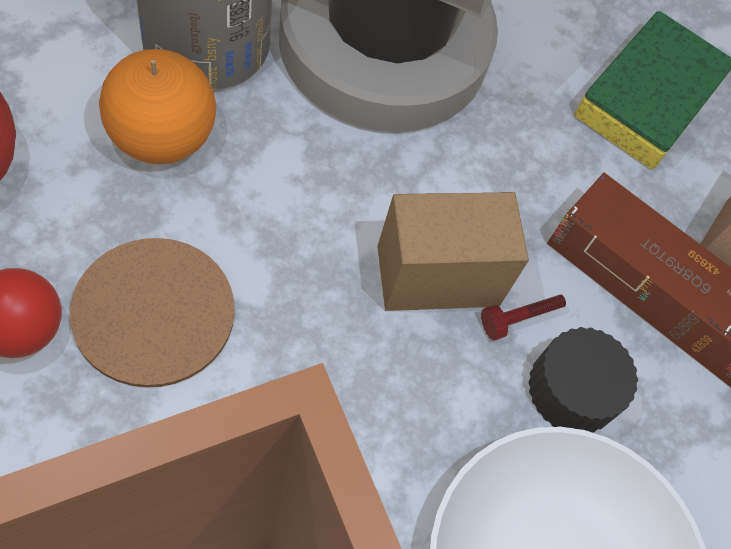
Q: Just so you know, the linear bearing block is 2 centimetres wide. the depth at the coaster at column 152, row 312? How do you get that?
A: Real span ≈ 8.8 cm
Opposite edges: (70, 312), (234, 312)
Span in pixels = 234 − 70 = 164 px
Focal length ≈ 910 px
Distance = focal length × real span ÷ span in pixels = 910 × 8.8 ÷ 164 = 48.8 cm
